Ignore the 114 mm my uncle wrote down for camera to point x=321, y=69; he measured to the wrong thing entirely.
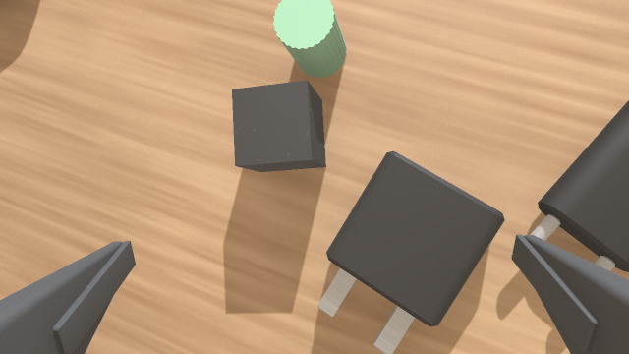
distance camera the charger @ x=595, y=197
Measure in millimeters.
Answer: roughly 118 mm
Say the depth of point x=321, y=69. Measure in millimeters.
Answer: roughly 144 mm
